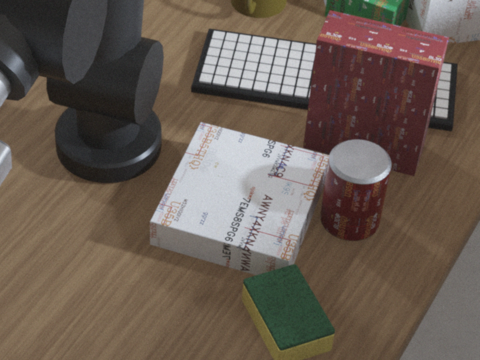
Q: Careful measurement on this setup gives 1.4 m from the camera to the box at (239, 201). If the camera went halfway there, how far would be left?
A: 0.7 m.
